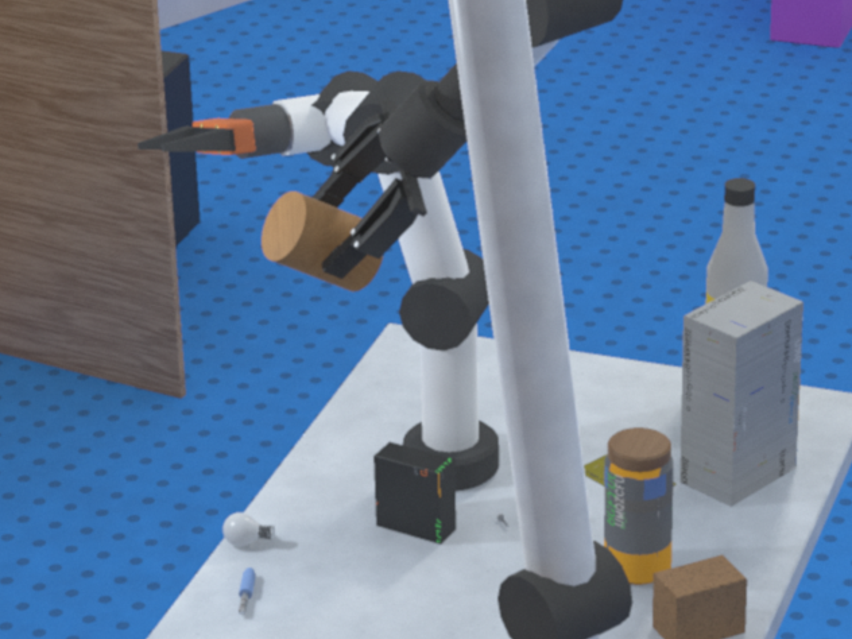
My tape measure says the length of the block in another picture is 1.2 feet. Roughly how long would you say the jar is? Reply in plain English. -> Around 0.5 feet, longest side.
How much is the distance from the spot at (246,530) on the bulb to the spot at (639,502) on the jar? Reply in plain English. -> approx 1.2 feet
